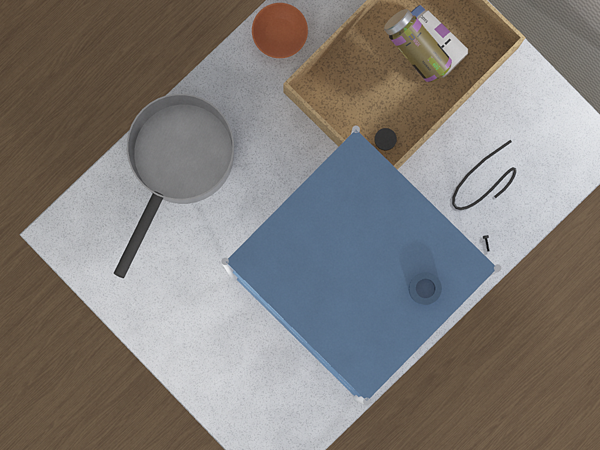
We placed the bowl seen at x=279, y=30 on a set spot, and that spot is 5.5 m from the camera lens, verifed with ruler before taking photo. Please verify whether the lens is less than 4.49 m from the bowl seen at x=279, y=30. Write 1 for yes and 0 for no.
0
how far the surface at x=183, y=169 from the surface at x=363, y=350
1 m
